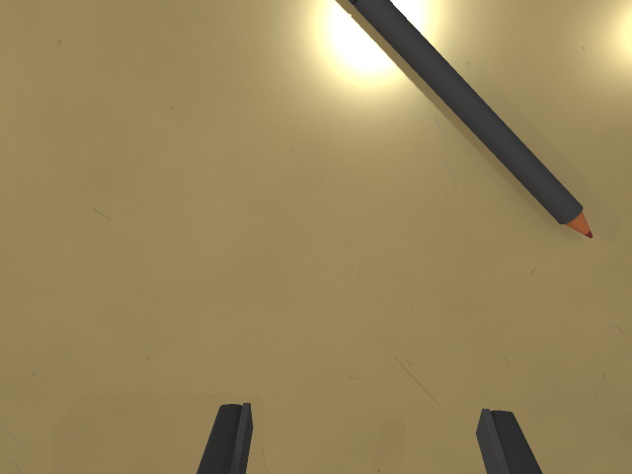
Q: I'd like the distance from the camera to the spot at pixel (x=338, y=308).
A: Maybe 20.6 centimeters.
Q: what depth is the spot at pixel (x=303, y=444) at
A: About 21.2 centimeters from the camera.
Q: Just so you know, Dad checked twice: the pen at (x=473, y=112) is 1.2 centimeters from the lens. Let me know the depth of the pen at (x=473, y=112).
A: About 19 centimeters, going by the photo. Is 1.2 centimeters a typo?
